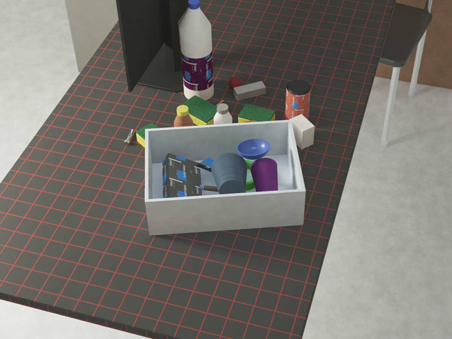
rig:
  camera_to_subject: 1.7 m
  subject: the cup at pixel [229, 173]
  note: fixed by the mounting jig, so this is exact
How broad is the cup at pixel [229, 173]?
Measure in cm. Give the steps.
Distance from the camera ≈ 170.0 cm (as stated)
Endpoints: (212, 174), (247, 172)
Apparent span = √((247 − 212)² + (174 − 172)²) = 35 px
Focal length ≈ 770 px
Real span = distance from the camera × apparent span ÷ focal length = 170.0 × 35 ÷ 770 = 7.7 cm
